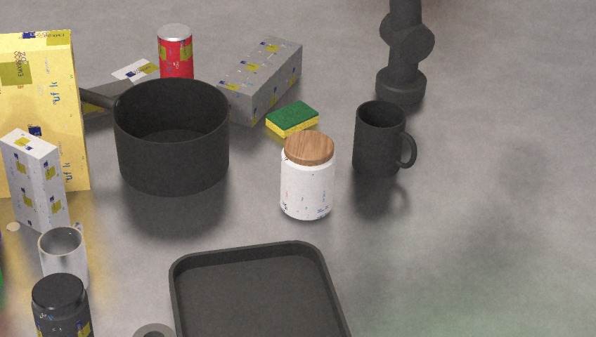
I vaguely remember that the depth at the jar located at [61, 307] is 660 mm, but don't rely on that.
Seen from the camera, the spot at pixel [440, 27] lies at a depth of 2018 mm.
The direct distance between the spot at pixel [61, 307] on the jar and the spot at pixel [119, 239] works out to 295 mm.
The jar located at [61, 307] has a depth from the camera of 1156 mm.
